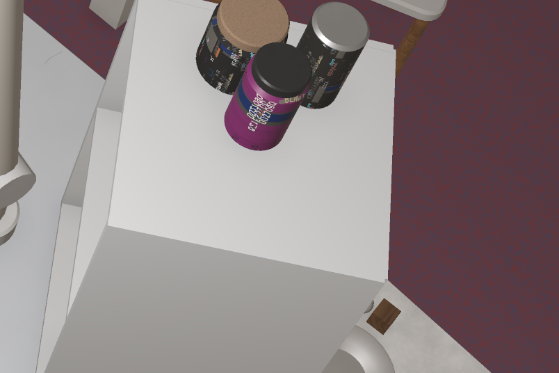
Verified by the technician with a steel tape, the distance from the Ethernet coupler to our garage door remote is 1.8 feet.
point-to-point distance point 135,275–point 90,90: 2.1 feet.
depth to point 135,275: 6.5 feet.
